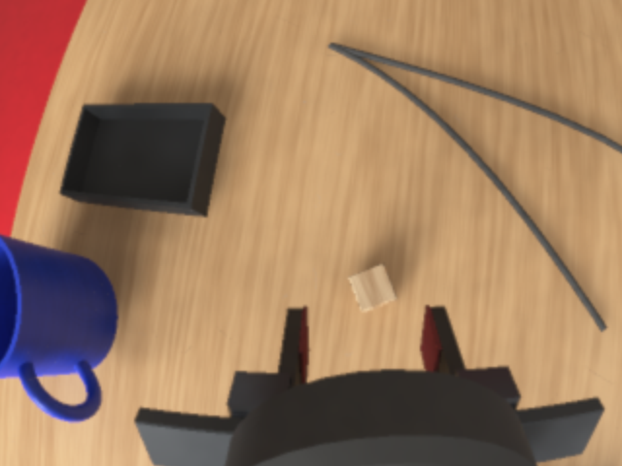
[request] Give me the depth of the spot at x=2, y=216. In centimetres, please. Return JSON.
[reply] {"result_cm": 128.7}
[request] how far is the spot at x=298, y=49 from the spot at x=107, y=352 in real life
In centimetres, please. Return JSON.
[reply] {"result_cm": 23.6}
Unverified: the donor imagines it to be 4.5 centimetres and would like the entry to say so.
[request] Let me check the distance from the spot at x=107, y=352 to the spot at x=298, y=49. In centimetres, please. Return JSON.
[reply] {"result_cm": 23.6}
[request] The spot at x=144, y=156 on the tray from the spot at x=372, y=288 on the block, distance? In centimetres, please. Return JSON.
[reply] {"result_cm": 17.5}
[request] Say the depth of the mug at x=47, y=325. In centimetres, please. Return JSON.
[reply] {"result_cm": 22}
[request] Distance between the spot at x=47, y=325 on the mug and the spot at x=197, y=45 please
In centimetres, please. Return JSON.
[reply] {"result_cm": 21.4}
